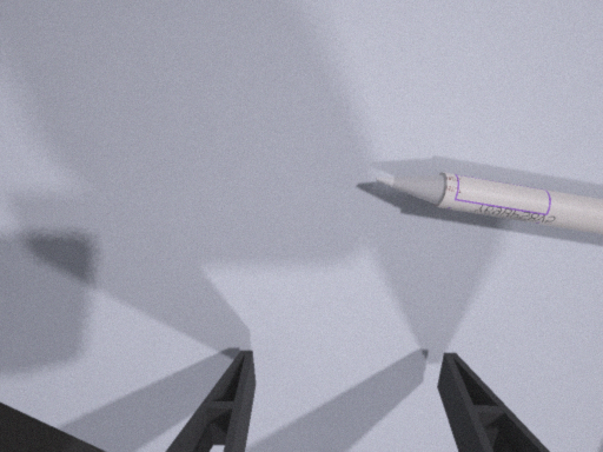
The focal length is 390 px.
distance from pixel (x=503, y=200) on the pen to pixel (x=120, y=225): 4.2 in
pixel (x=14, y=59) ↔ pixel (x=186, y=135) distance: 1.7 in
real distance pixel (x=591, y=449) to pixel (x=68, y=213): 8.3 in
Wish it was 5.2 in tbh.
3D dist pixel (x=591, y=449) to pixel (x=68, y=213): 8.3 in
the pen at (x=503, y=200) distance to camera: 3.9 in
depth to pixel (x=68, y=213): 4.4 in
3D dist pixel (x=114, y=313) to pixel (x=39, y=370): 1.7 in
